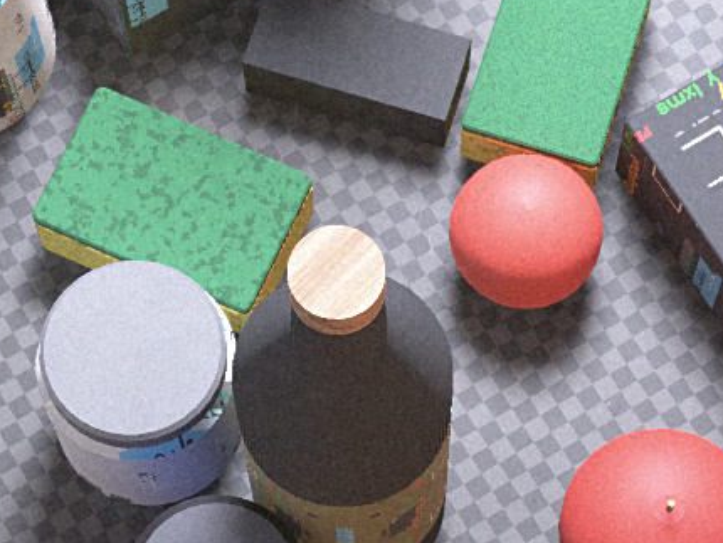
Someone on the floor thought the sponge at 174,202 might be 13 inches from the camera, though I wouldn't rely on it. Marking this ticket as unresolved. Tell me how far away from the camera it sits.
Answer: It's 47 inches away.
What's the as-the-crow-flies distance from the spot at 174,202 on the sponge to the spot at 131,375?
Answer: roughly 4.2 inches
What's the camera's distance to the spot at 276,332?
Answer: 38.7 inches or so.
